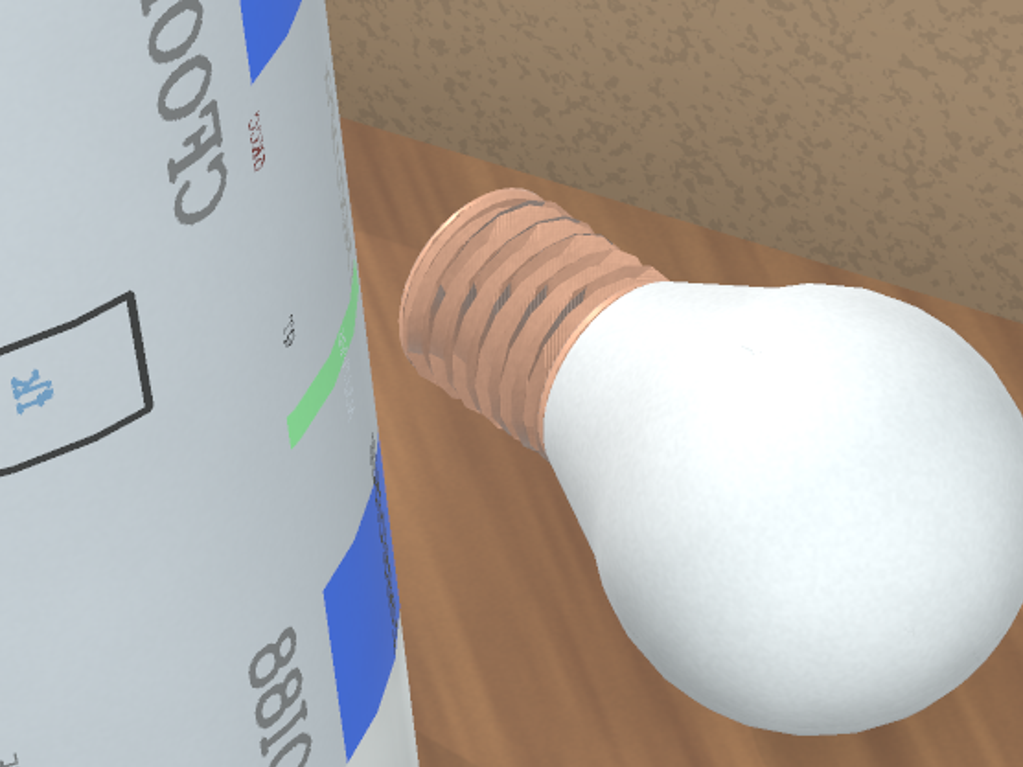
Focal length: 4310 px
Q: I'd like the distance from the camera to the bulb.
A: 454 mm.
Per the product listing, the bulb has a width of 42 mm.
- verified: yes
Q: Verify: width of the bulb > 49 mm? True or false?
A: False.
